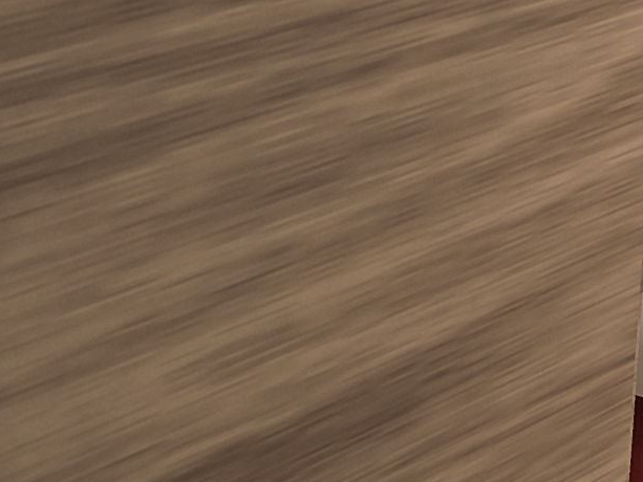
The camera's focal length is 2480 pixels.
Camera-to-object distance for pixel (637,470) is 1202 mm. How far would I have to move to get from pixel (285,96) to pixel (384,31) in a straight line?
52 mm

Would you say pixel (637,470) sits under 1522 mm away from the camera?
yep

